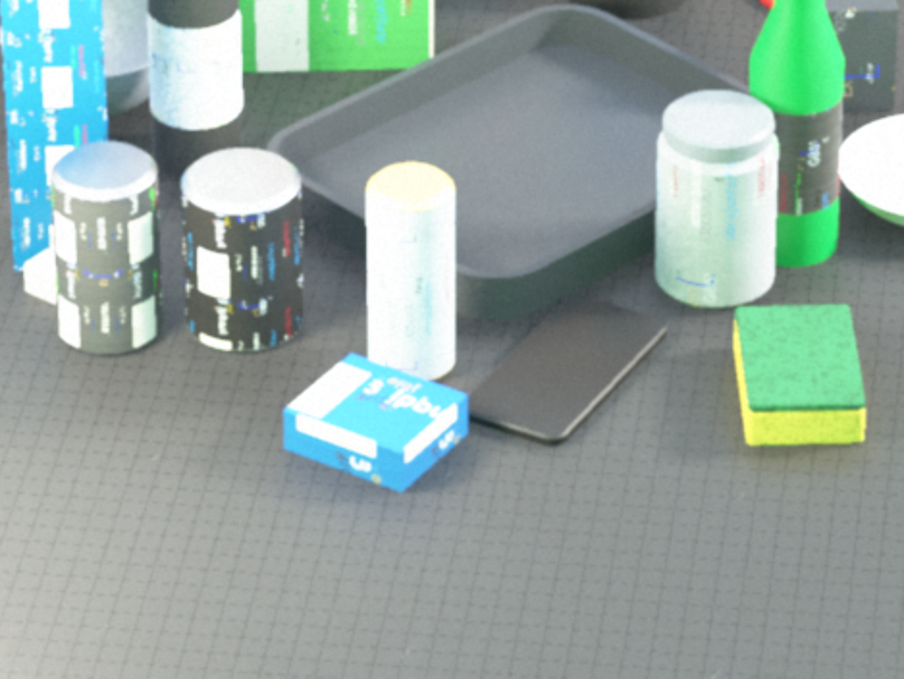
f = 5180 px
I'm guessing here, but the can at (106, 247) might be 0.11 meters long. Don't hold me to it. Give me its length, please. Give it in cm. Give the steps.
Distance ≈ 323.5 cm
Opposite edges: (102, 141), (111, 355)
Span in the image = √((111 - 102)² + (355 - 141)²) = 214 px
Physical span = distance · span in the image / focal length = 323.5 · 214 / 5180 = 13.4 cm
